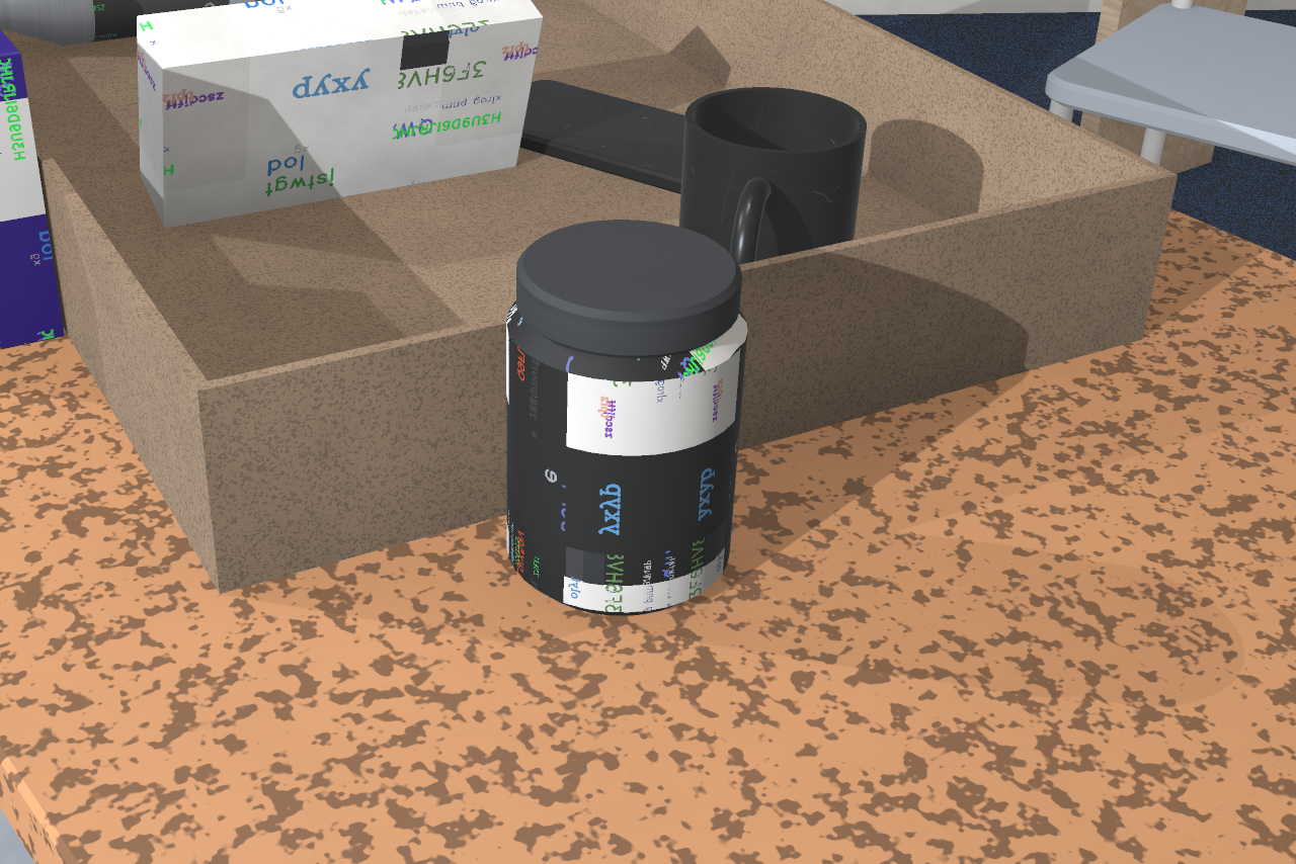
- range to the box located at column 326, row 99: 30 inches.
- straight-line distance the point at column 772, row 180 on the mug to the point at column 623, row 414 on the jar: 7.8 inches.
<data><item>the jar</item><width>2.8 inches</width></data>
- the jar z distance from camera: 19.5 inches.
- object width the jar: 2.8 inches.
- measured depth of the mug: 26 inches.
